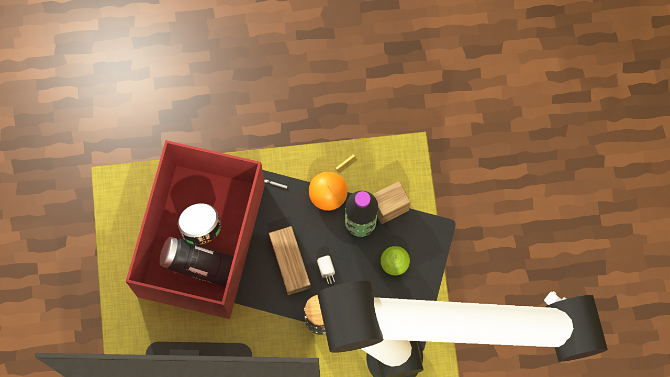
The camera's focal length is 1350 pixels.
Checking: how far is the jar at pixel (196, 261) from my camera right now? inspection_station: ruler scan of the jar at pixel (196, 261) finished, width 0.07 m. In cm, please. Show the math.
Real size = 7.0 cm (given)
Edges: (191, 276), (201, 245)
Size in pixels = √((201 − 191)² + (276 − 245)²) = 33 px
Depth = focal length × real size ÷ size in pixels = 1350 × 7.0 ÷ 33 = 286.4 cm
